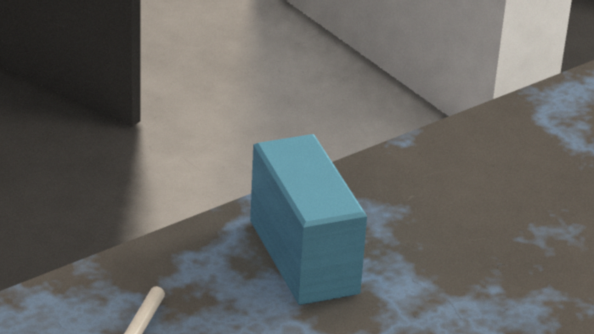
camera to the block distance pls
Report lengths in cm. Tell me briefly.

Its depth is about 63.9 centimeters.

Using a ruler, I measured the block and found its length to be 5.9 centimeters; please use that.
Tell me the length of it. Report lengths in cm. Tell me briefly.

5.9 centimeters, going by the figure you gave.

